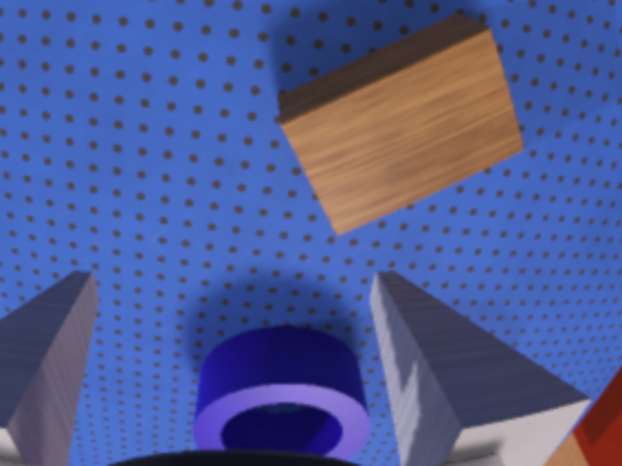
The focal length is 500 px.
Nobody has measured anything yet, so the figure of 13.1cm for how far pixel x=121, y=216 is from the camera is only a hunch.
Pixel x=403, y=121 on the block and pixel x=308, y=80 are 5.3cm apart.
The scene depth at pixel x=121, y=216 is 26.1cm.
